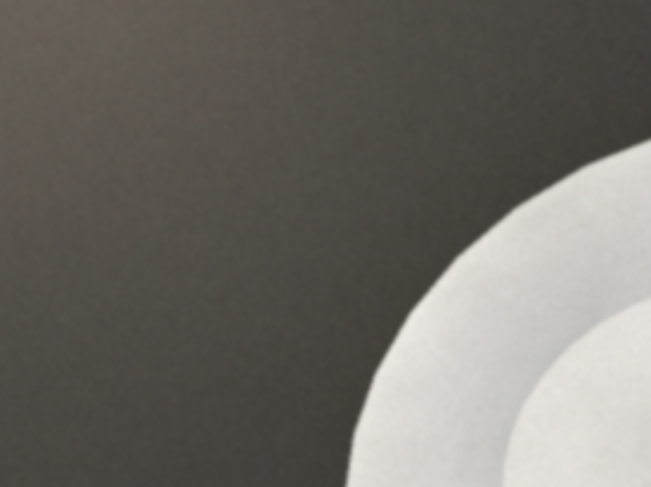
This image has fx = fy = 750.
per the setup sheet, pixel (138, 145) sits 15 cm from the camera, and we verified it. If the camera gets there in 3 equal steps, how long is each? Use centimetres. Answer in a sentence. Going by the figure you gave, it's 5 cm.
